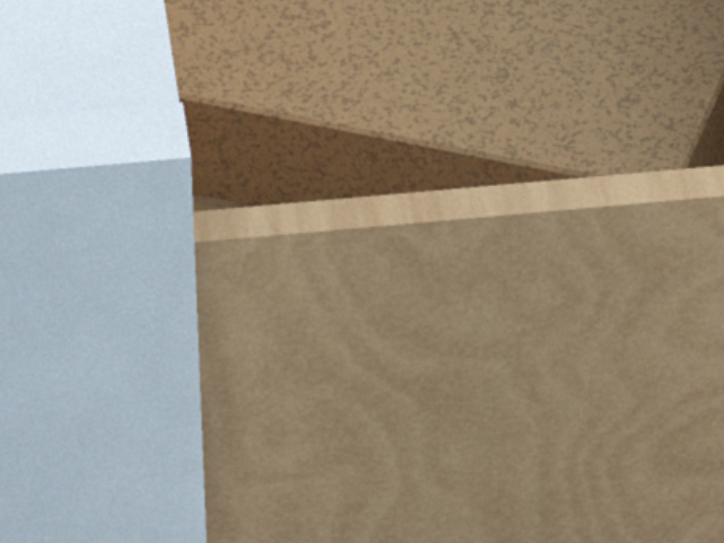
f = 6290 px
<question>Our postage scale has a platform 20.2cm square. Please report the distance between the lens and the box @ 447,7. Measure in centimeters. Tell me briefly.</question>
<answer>Around 123 cm.</answer>
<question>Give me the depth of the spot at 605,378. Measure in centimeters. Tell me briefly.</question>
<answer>Close to 110.6 cm.</answer>
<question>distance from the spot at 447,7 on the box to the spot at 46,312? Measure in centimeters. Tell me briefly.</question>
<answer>It's about 20.2 cm.</answer>
